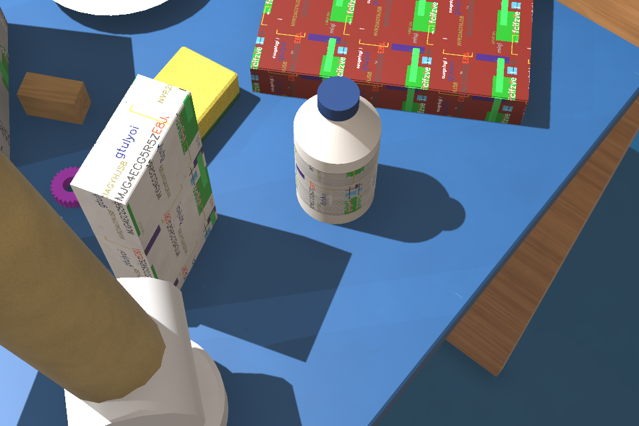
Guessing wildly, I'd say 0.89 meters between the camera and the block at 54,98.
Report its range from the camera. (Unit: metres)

0.75

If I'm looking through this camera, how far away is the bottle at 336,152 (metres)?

0.64

